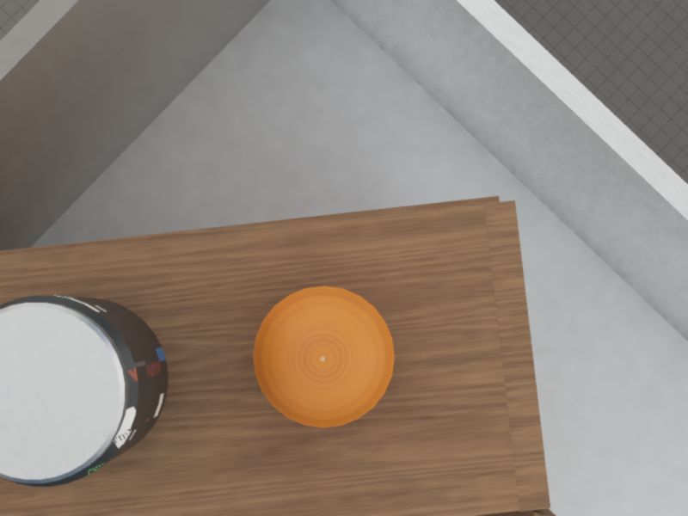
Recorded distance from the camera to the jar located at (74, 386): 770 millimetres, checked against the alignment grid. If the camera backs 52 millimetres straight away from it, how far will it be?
822 millimetres
